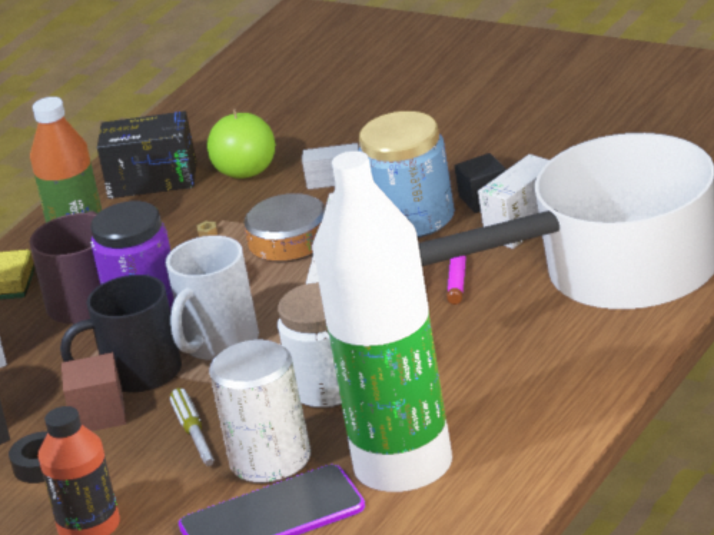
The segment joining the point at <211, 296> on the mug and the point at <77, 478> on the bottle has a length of 1 foot.
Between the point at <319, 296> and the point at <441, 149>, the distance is 1 foot.
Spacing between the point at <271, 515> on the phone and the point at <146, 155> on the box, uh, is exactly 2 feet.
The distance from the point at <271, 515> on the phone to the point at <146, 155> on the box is 2 feet.
